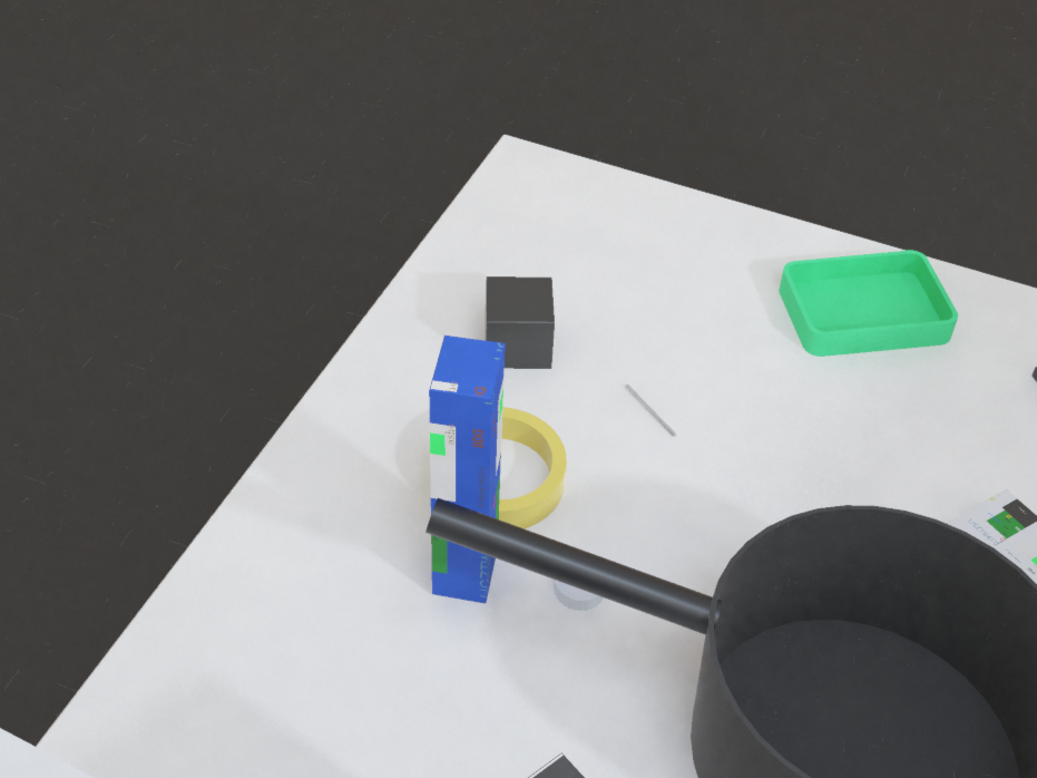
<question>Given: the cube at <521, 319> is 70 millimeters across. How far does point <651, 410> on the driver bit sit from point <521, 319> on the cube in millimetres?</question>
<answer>approx. 159 millimeters</answer>
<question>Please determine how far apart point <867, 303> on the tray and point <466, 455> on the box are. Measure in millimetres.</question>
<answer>approx. 615 millimeters</answer>
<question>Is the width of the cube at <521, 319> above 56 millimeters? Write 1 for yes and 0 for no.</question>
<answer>1</answer>
